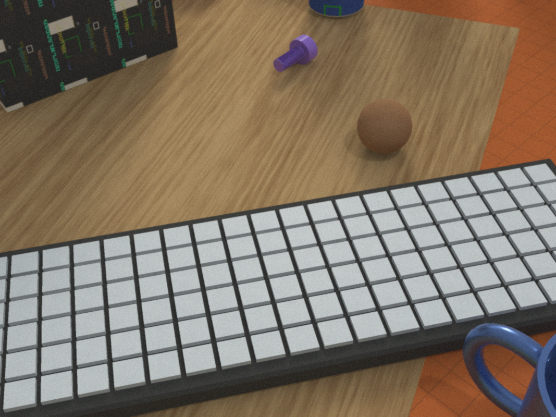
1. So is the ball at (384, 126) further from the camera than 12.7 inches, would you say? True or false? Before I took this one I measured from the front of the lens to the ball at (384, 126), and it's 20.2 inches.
true
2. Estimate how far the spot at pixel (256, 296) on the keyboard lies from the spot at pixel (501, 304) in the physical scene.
about 5.5 inches
